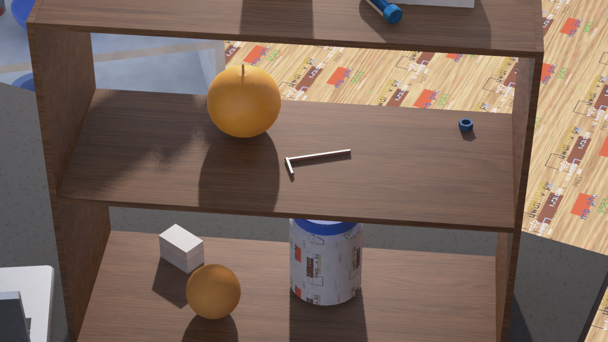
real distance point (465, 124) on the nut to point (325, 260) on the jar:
0.2 m
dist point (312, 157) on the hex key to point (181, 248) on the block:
0.22 m
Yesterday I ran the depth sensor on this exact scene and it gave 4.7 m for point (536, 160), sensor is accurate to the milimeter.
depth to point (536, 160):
4.7 m
